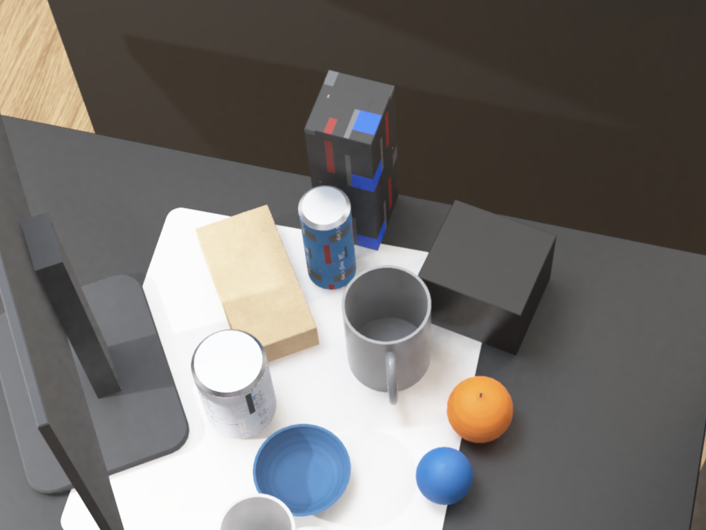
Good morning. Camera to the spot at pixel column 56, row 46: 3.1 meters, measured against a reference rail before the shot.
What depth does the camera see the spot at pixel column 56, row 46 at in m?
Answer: 3.1 meters
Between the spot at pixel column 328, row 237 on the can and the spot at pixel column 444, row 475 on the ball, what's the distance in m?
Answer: 0.31 meters
